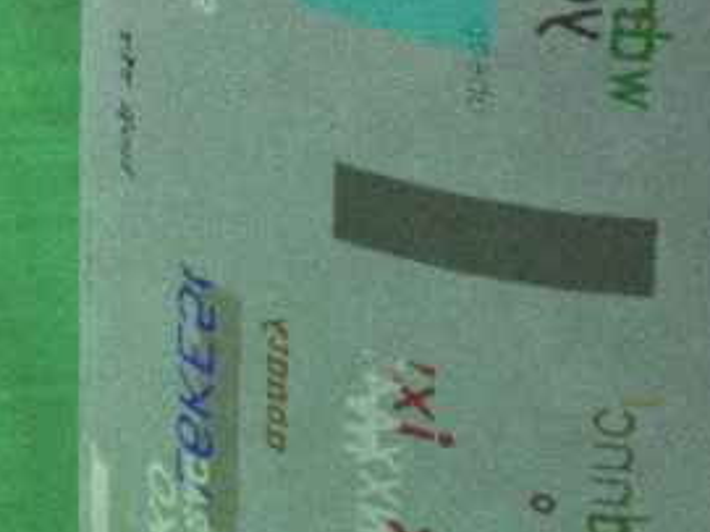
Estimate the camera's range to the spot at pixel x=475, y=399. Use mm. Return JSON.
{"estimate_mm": 421}
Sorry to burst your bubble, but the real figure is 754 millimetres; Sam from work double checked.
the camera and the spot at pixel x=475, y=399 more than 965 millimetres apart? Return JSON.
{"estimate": false}
